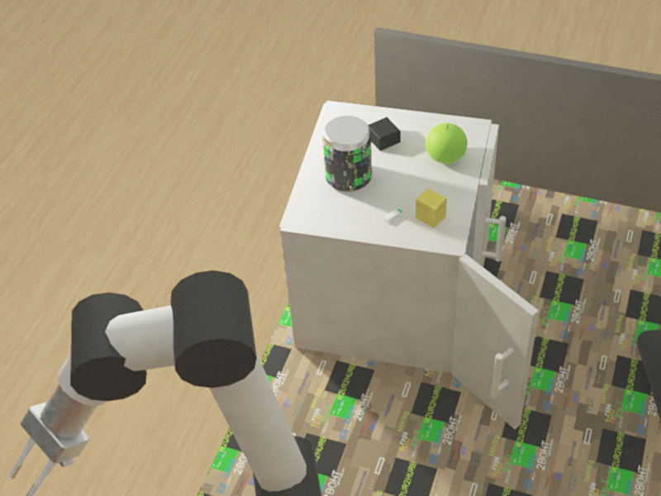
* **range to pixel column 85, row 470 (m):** 2.7
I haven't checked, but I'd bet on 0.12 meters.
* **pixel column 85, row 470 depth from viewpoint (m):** 2.7
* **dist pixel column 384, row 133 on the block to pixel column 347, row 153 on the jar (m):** 0.14
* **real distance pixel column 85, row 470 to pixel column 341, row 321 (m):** 1.18
